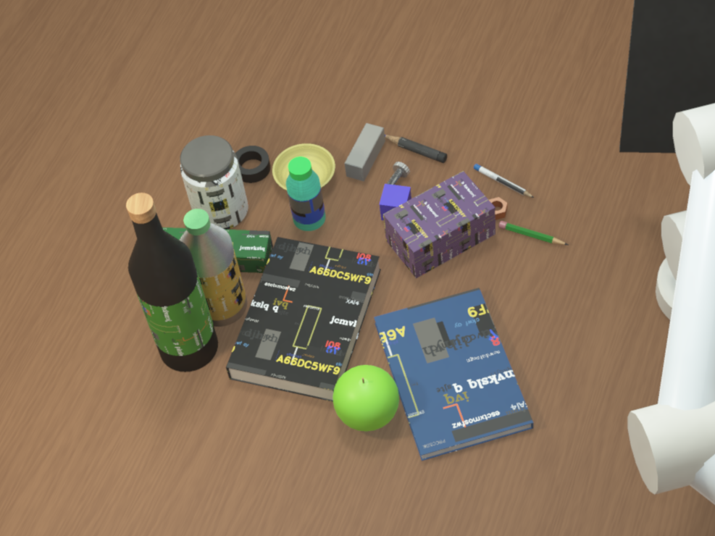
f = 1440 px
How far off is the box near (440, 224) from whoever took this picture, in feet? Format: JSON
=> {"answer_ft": 6}
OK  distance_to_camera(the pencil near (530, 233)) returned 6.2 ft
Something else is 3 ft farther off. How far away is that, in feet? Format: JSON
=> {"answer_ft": 9.2}
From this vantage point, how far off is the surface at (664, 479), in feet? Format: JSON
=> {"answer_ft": 4.9}
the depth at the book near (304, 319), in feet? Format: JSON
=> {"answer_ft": 6}
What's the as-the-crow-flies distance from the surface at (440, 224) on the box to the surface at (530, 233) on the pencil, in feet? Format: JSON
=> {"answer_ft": 0.4}
